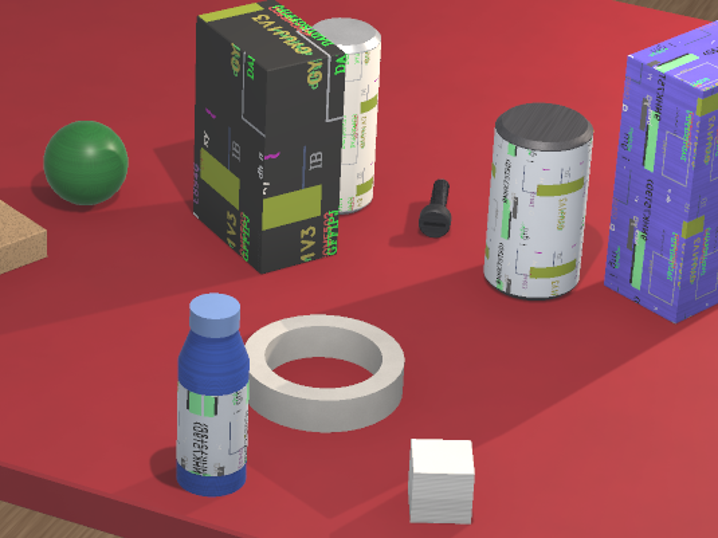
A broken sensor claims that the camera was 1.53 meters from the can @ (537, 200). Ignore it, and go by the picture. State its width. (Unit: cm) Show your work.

Depth ≈ 191.0 cm
Edges: (490, 198), (585, 205)
Size in pixels = √((585 − 490)² + (205 − 198)²) = 95 px
Focal length ≈ 2830 px
True size = depth × size in pixels / focal length = 191.0 × 95 / 2830 = 6.4 cm
